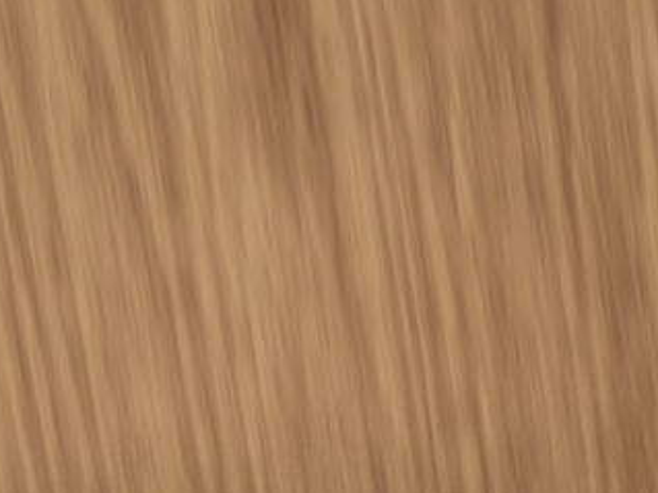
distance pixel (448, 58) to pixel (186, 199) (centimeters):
7
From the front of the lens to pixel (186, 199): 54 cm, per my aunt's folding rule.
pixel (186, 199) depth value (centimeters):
54
